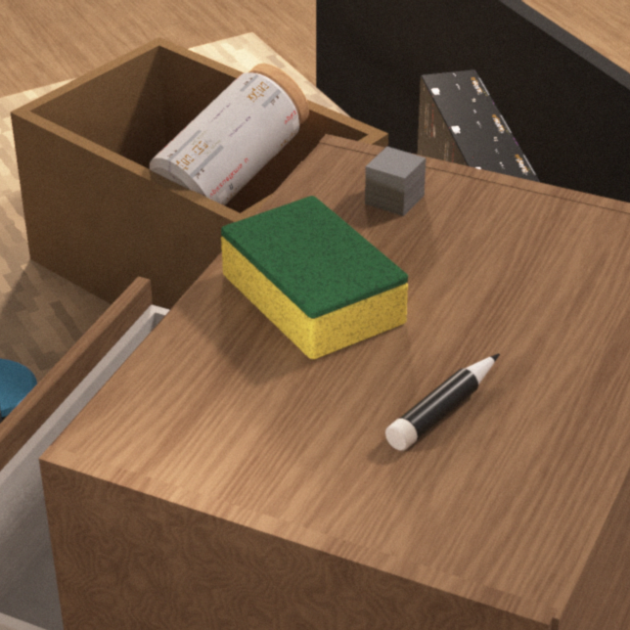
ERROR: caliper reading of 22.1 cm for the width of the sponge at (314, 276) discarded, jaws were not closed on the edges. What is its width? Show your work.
Distance from the camera ~ 103.7 cm
Edge pixels: (270, 320), (356, 230)
Size in pixels = sqrt((356 - 270)**2 + (320 - 230)**2) = 124 px
Focal length ~ 1630 px
Physical size = distance from the camera * size in pixels / focal length = 103.7 * 124 / 1630 = 7.9 cm
